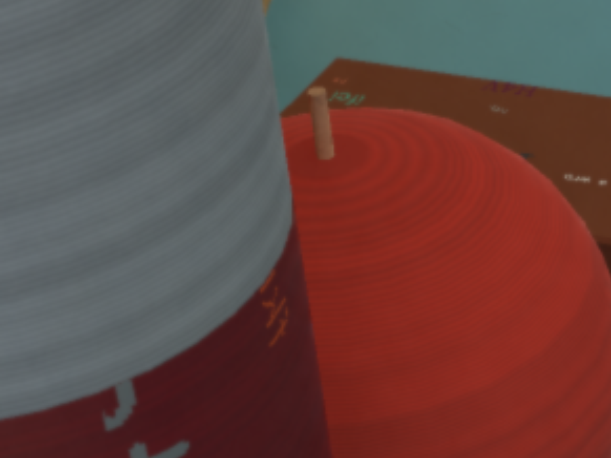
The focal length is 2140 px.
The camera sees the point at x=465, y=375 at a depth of 28.1 cm.
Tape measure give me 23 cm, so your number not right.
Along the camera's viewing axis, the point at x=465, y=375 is 23 cm out.
